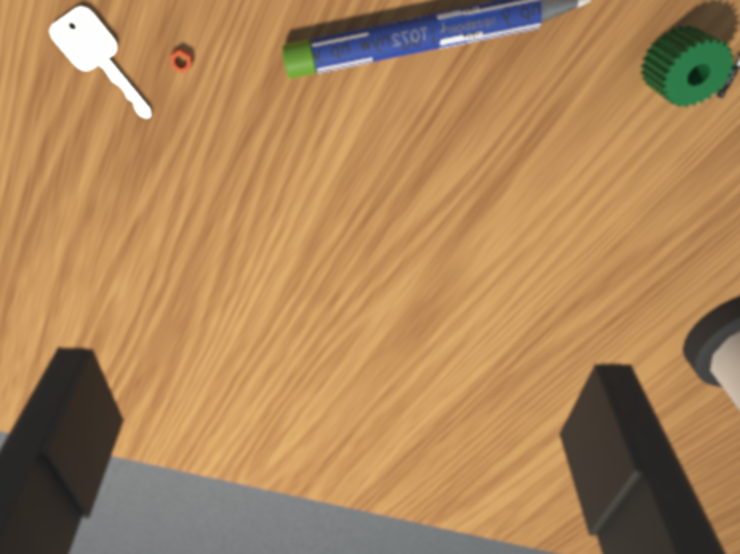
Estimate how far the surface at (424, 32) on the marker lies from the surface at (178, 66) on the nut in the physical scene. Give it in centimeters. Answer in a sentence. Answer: The vector from the surface at (178, 66) on the nut to the surface at (424, 32) on the marker has a length of 12.1 centimeters.
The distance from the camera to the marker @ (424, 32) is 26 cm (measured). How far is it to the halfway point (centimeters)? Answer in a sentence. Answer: Going by the figure you gave, it's 13 centimeters.
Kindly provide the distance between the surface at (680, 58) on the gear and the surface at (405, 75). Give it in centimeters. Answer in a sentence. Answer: A straight line from the surface at (680, 58) on the gear to the surface at (405, 75) would be 13 centimeters long.
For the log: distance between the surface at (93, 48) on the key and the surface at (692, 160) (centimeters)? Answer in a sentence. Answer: The direct distance between the surface at (93, 48) on the key and the surface at (692, 160) works out to 33.3 centimeters.
